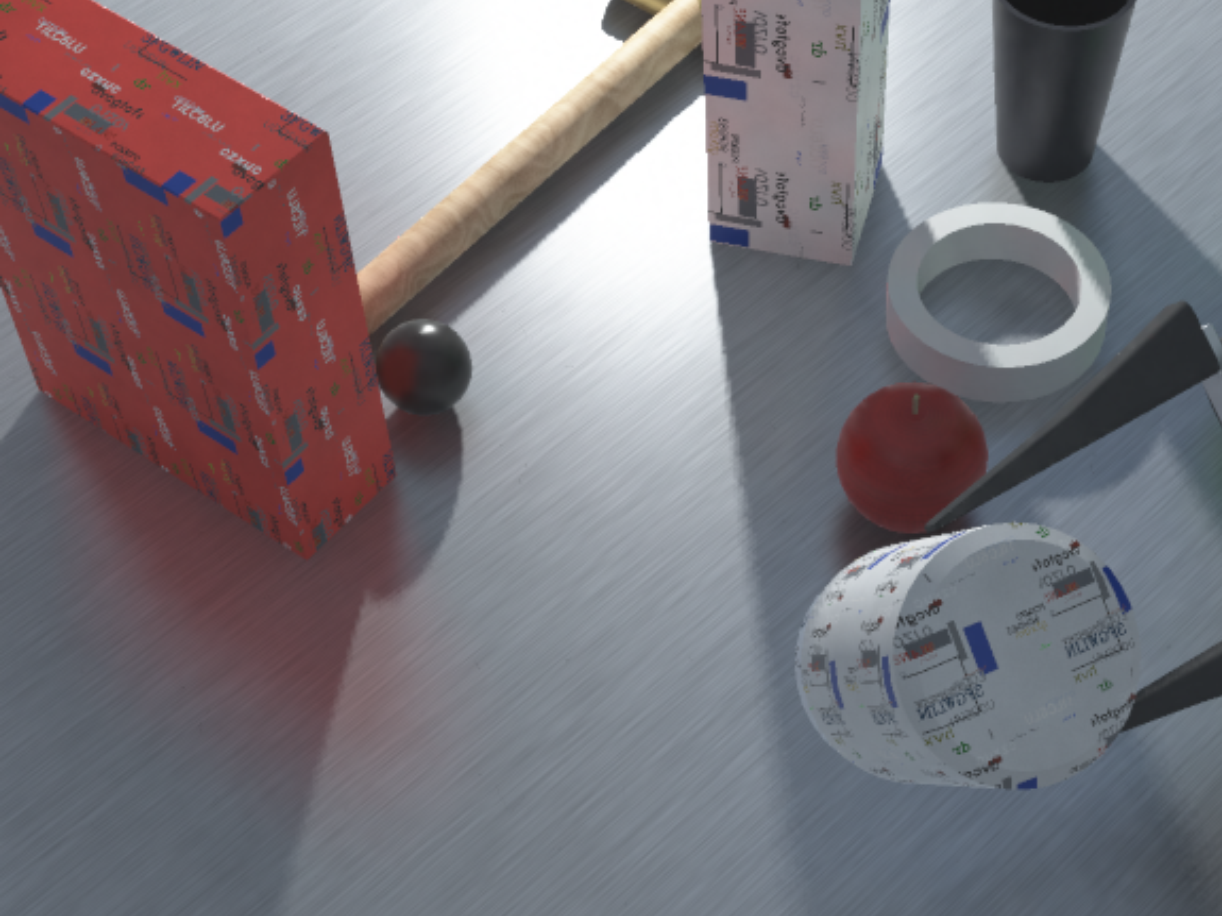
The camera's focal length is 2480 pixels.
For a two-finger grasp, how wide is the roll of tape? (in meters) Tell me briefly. Just about 0.101 metres.
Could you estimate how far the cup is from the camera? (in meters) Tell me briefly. It's roughly 1.135 metres from the lens.
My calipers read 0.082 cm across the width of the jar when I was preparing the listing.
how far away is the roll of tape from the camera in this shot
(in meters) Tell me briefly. Close to 1.168 metres.
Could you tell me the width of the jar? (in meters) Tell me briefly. I think there's been a mix-up: it looks like 0.082 metres, not 0.082 cm.
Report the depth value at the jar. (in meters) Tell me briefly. I'd estimate 0.79 metres.
